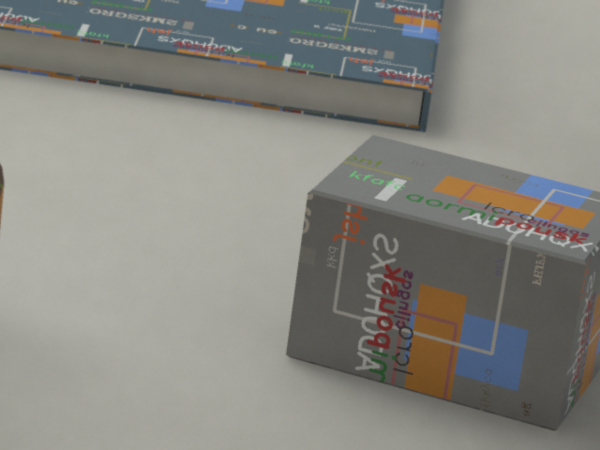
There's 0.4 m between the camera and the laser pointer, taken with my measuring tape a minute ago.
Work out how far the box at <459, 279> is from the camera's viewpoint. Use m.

It's roughly 0.682 m from the lens.

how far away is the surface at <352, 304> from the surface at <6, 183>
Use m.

I'd say 0.132 m.

